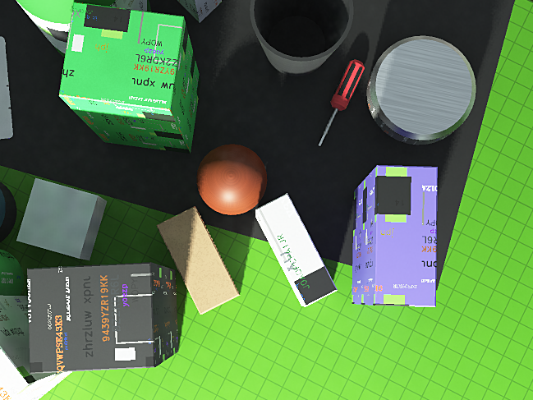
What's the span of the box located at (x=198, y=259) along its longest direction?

7.6 cm.

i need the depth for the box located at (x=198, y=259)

84.6 cm.

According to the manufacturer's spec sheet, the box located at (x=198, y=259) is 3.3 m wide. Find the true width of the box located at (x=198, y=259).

About 3.3 cm, going by the photo. Is 3.3 m a typo?

